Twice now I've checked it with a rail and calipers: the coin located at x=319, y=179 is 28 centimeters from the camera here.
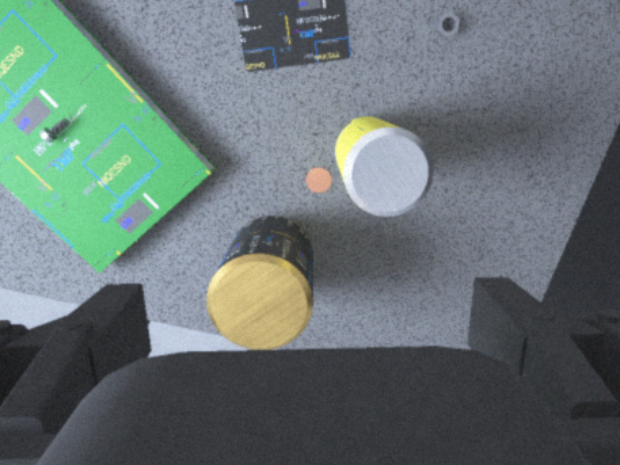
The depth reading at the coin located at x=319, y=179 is 28 centimeters.
